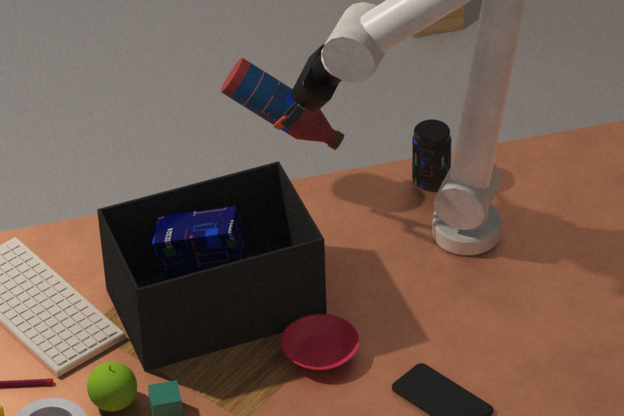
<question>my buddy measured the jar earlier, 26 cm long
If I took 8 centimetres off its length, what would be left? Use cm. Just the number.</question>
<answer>18</answer>
